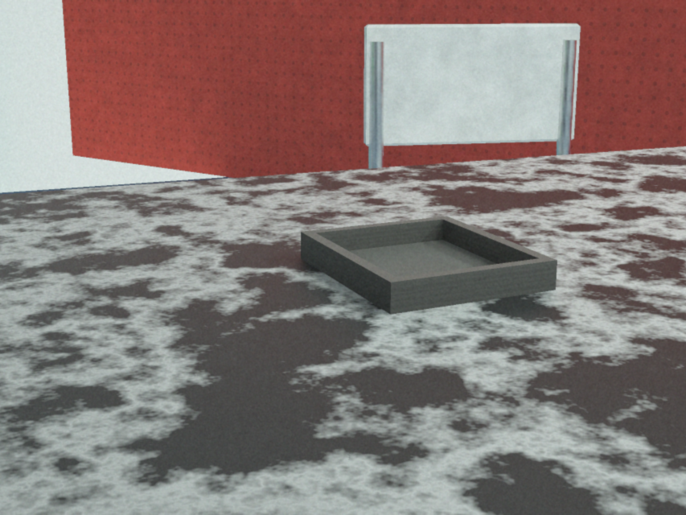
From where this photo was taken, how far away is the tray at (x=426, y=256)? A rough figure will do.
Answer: 53 cm.
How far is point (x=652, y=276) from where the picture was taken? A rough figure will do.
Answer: 50 cm.
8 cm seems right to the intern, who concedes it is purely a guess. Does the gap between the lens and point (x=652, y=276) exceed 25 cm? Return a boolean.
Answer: True
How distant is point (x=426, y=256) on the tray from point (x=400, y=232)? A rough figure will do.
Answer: 3 cm.
